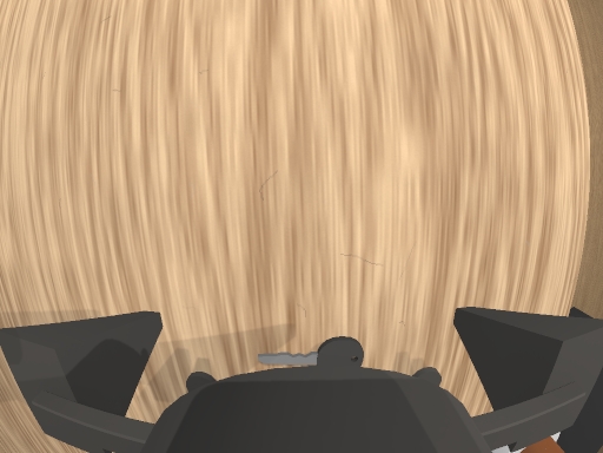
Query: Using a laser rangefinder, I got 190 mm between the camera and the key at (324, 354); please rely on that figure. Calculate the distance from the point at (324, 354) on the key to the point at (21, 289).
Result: 257 mm.
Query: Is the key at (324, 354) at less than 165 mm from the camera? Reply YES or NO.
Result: NO.
